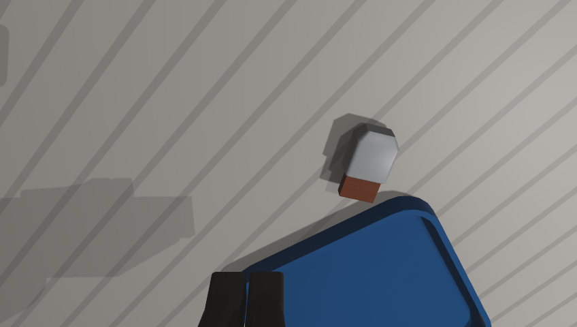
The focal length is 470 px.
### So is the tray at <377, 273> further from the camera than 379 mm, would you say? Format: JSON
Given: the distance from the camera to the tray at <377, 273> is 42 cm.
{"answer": true}

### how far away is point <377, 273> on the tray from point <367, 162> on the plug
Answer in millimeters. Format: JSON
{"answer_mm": 126}

